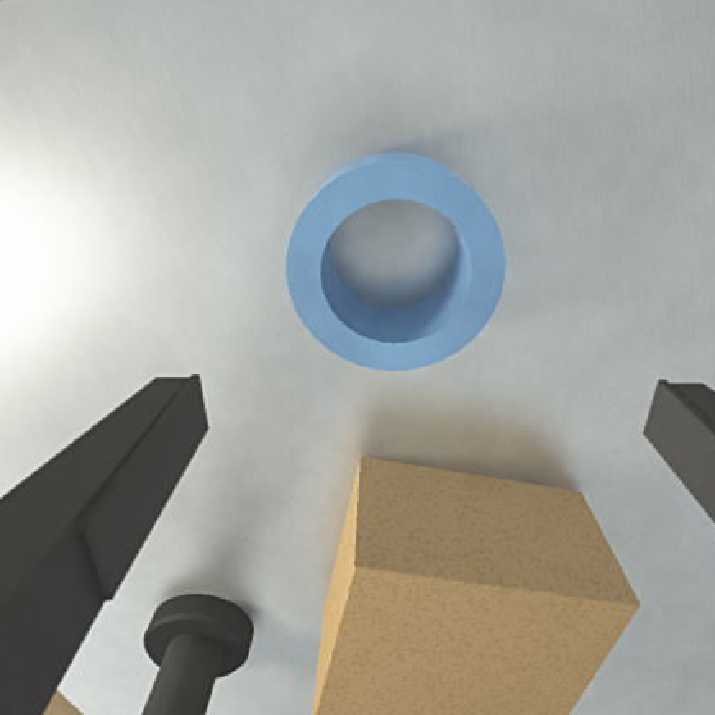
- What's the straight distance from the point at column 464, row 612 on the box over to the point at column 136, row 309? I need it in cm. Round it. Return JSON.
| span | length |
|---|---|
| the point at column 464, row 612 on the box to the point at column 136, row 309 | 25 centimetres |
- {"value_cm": 25}
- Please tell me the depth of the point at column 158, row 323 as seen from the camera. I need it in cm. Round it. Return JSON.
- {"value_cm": 28}
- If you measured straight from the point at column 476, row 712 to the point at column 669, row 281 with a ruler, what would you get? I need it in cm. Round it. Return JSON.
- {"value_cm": 29}
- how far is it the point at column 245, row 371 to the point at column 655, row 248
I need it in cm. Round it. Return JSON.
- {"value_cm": 25}
